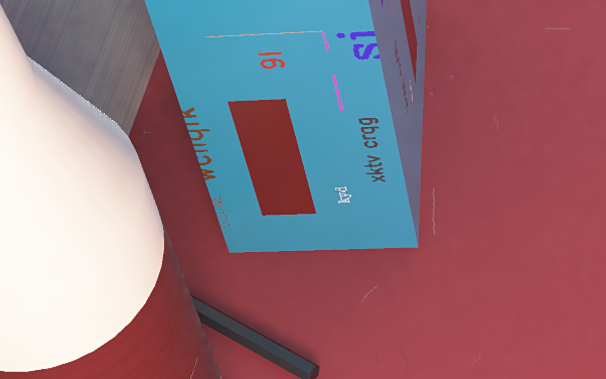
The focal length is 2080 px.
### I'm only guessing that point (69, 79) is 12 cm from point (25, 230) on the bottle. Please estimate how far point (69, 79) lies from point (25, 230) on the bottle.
16.3 cm.

